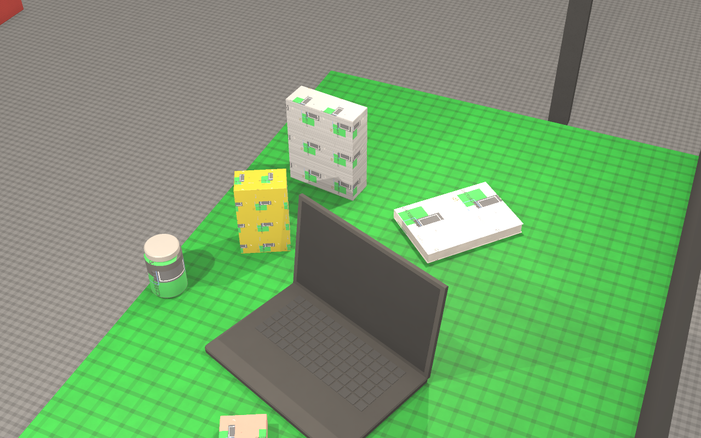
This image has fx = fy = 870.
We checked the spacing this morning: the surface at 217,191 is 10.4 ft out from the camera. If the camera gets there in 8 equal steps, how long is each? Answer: 1.3 ft
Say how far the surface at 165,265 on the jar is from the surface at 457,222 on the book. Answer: 1.9 ft
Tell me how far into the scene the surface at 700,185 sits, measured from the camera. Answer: 5.2 ft
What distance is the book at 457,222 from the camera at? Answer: 5.8 ft
